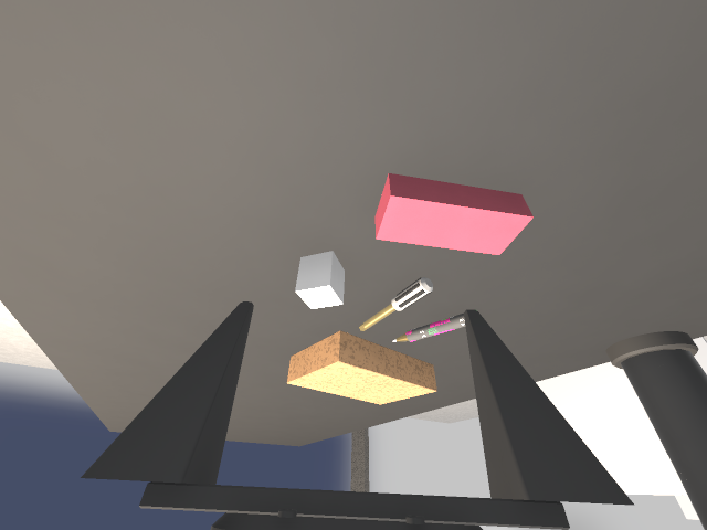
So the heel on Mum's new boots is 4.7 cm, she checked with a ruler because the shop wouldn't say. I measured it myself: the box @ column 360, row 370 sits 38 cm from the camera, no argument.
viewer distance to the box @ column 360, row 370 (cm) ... 38
